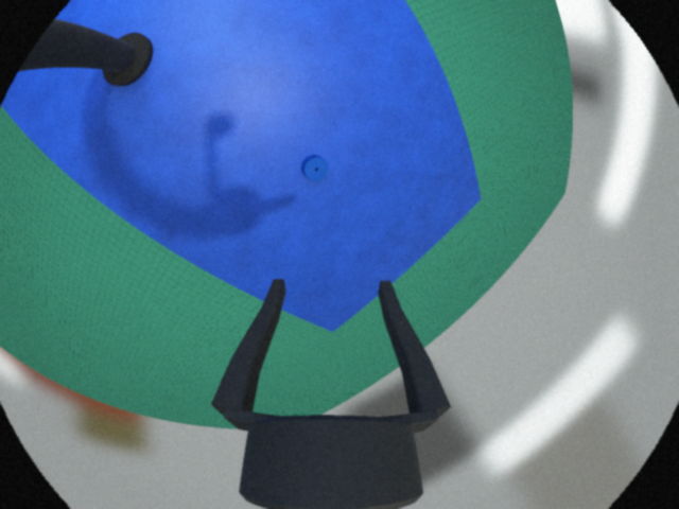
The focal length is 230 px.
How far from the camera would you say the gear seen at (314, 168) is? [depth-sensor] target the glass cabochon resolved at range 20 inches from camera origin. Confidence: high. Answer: 15.2 inches
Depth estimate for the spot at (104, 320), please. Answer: 45.1 inches
